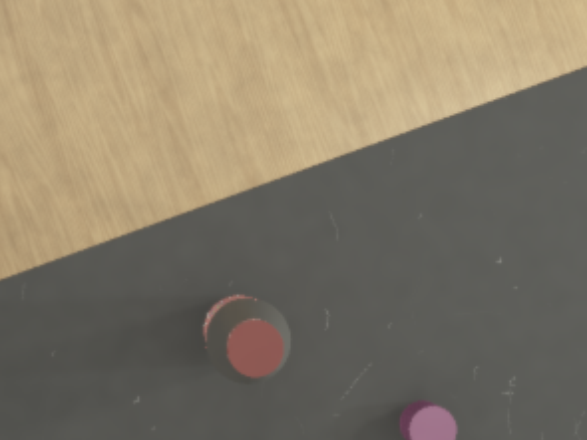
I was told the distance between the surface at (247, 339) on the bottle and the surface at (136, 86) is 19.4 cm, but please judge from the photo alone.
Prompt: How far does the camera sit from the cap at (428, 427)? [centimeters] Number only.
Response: 51.5

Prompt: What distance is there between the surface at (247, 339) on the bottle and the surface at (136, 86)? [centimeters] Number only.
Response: 96.2

